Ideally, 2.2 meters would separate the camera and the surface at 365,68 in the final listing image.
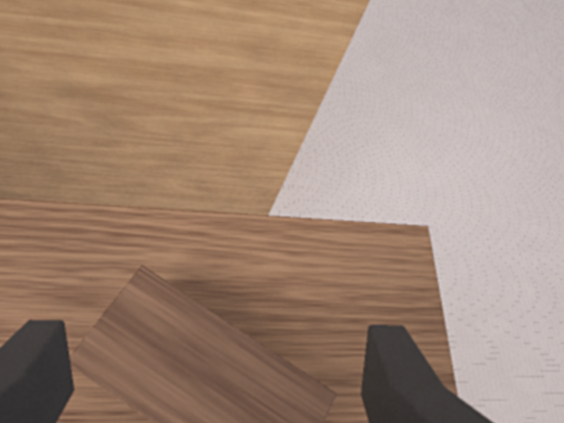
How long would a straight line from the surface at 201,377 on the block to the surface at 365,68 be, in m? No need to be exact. 1.61 meters
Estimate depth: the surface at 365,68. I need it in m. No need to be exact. 1.66 meters
